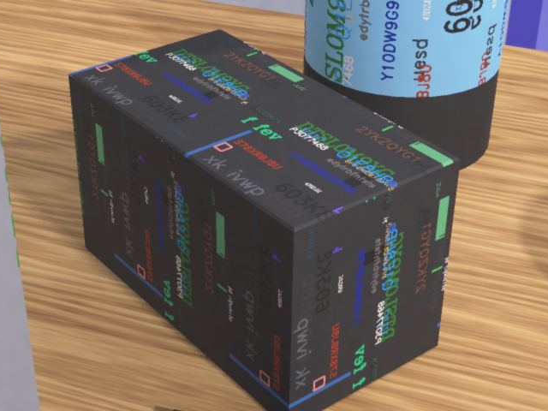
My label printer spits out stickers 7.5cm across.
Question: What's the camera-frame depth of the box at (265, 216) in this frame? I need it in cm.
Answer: 30.6cm

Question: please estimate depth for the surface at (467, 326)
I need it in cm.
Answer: 38.2cm

